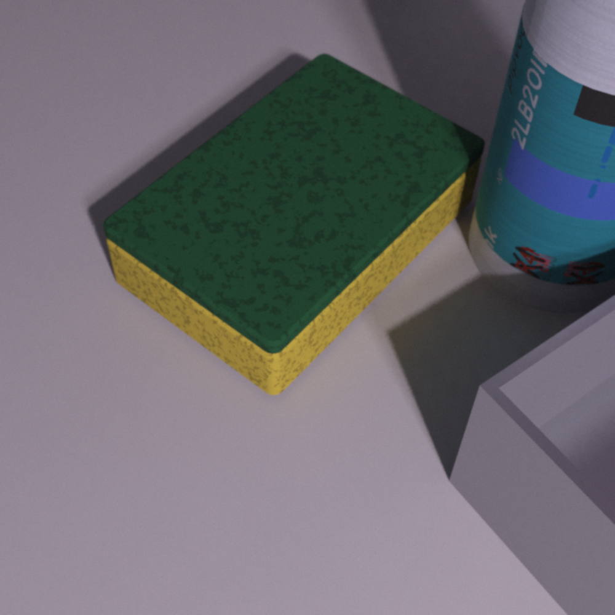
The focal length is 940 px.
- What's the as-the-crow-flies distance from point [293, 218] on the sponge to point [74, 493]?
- 10.4cm
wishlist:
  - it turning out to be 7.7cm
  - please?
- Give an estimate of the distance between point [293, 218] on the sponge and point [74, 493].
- 10.4cm
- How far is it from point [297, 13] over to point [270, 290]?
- 17.3cm
